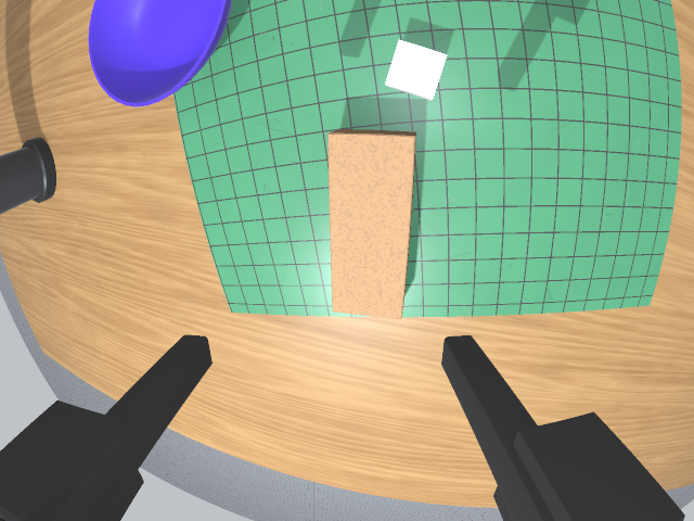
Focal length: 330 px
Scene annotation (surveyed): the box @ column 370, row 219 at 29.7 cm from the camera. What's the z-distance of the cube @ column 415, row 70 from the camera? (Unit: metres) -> 0.235 m
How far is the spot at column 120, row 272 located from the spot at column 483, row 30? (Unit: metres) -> 0.618 m
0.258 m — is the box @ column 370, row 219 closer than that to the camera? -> no
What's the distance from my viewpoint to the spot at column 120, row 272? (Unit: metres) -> 0.484 m
